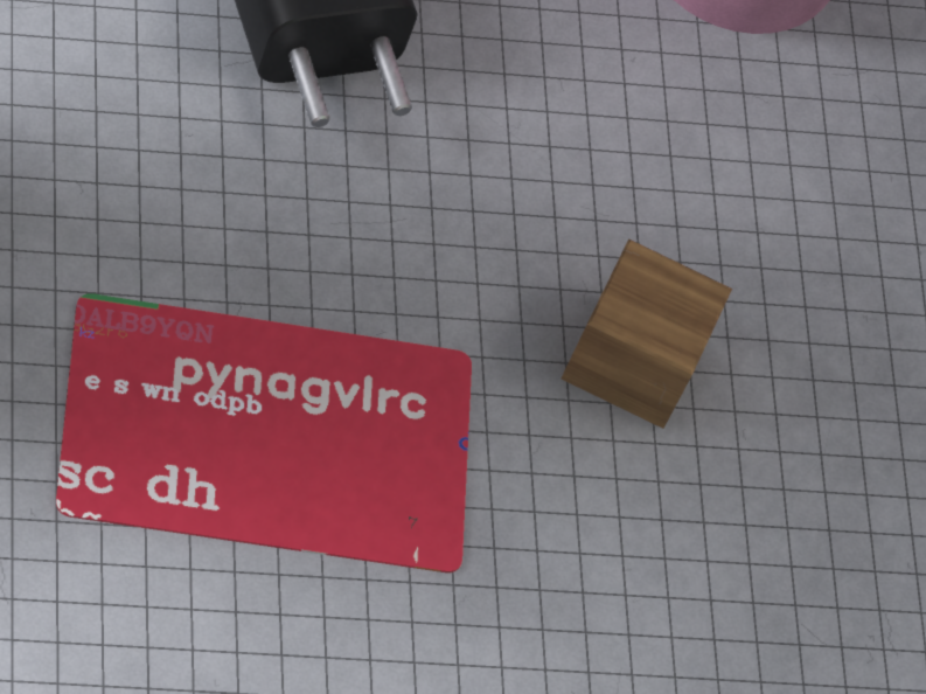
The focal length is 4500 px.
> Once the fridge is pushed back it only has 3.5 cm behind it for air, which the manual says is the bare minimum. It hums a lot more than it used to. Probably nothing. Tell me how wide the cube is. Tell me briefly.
Close to 2.4 cm.
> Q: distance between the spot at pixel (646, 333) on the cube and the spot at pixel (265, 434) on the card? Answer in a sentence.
It comes to 8.3 cm.
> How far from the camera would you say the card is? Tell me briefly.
Maybe 94.8 cm.
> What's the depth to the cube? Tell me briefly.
About 95 cm from the camera.
